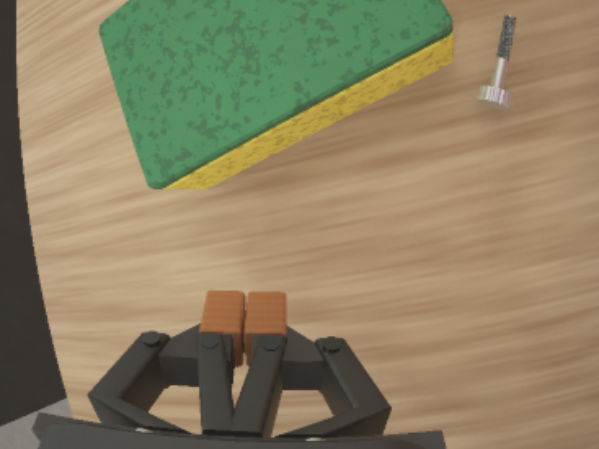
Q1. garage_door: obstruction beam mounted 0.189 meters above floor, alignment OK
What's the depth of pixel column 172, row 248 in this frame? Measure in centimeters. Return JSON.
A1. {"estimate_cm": 19.7}

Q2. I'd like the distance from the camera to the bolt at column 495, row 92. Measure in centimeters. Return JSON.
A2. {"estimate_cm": 14}

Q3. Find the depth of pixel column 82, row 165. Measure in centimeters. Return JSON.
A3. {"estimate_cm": 21.2}

